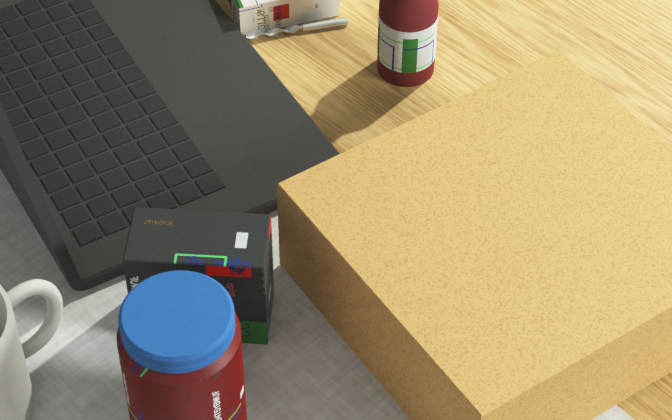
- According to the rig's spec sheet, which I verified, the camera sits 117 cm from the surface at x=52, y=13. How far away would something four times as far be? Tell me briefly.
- That comes to 468 cm.
